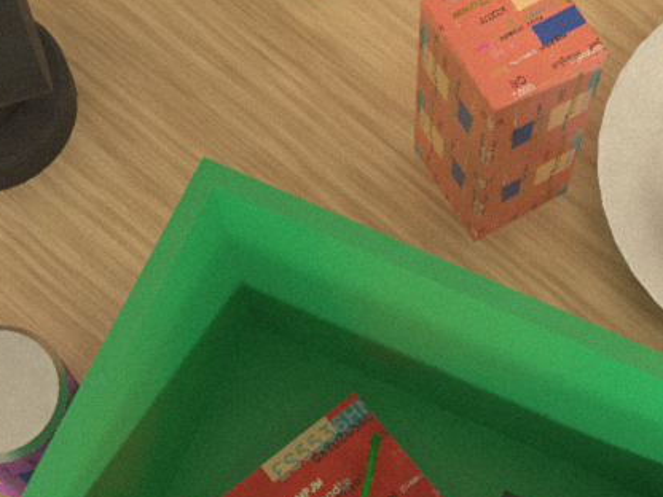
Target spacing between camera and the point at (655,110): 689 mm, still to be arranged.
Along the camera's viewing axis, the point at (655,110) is 962 mm out.
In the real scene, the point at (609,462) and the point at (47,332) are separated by 339 mm, point to point.
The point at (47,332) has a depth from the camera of 940 mm.
